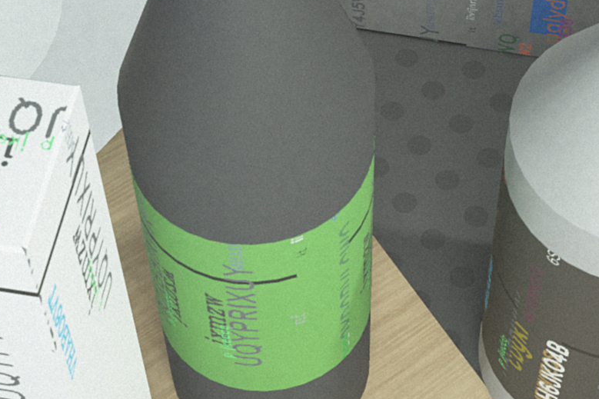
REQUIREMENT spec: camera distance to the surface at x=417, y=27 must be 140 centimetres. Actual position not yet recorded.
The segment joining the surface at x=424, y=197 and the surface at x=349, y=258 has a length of 12.1 centimetres.
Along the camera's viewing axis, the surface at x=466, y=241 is 51.4 centimetres out.
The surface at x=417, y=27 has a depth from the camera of 55.3 centimetres.
